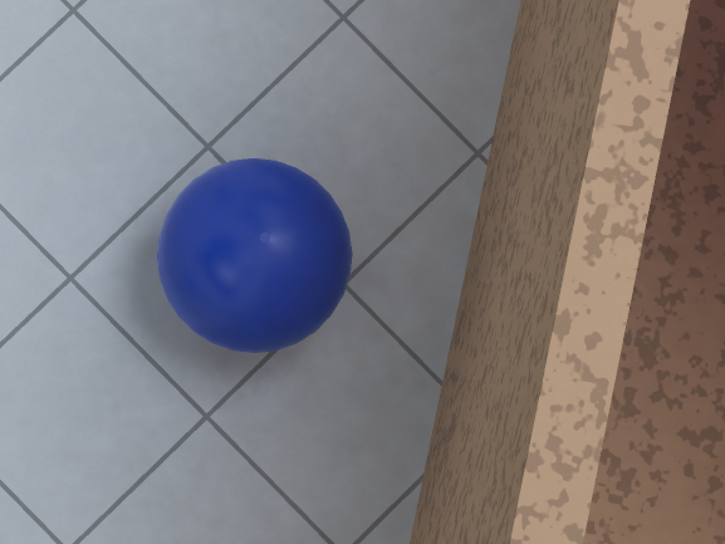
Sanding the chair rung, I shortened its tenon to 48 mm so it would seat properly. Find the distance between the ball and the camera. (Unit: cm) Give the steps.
Physical size: about 3.9 cm
Edges: (172, 204), (335, 305)
Size in the image = sqrt((335 - 172)^2 + (305 - 204)^2) = 192 px
Focal length: about 5640 px
Depth = focal length * physical size / size in the image = 5640 * 3.9 / 192 = 114.6 cm
